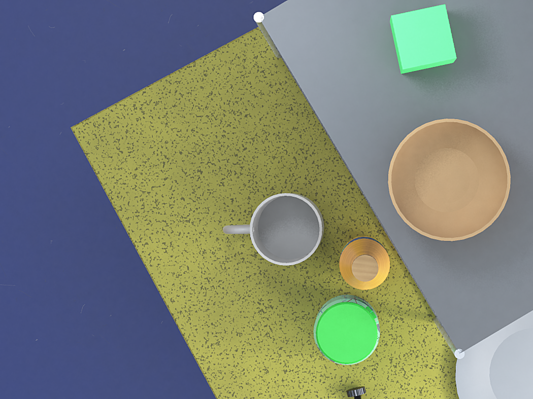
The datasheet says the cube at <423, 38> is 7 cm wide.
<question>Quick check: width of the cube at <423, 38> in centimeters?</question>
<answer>7 cm</answer>
